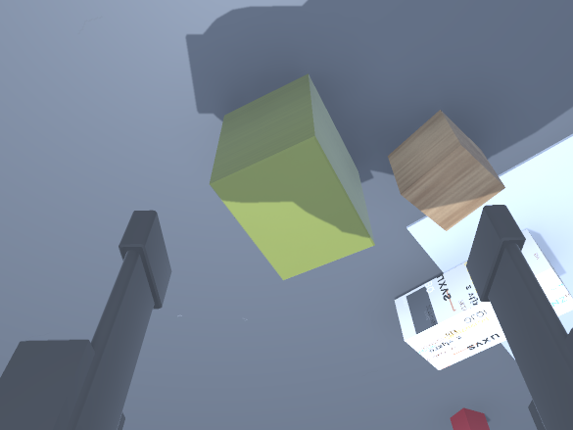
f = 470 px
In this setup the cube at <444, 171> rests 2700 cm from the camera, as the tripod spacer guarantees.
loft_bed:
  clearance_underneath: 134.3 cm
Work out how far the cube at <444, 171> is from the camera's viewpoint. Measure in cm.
That 2700 cm doesn't fit this picture. I'd estimate 23.2 cm.
